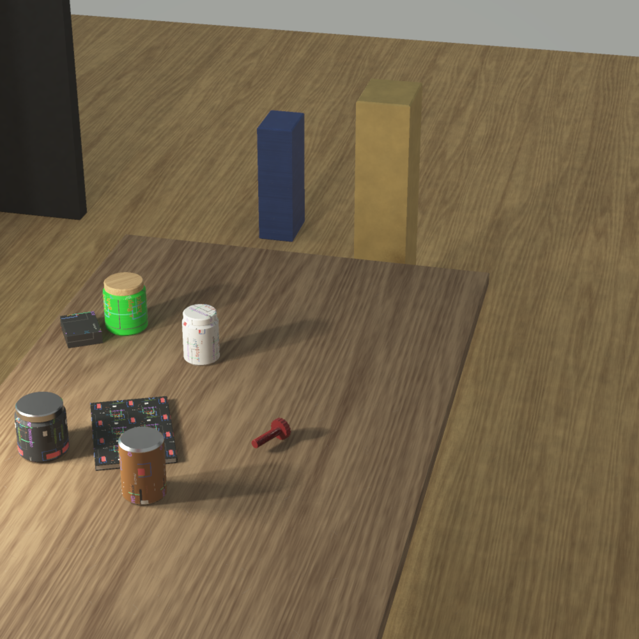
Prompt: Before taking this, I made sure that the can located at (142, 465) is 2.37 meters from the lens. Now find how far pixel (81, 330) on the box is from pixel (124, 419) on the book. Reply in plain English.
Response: Straight line: 0.32 meters.

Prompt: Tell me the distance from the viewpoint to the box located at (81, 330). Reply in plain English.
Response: It's 2.87 meters away.

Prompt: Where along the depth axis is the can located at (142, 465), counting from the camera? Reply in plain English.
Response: The camera is 2.37 meters from the can located at (142, 465).

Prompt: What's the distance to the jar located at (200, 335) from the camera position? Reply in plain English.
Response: The depth is 2.77 meters.

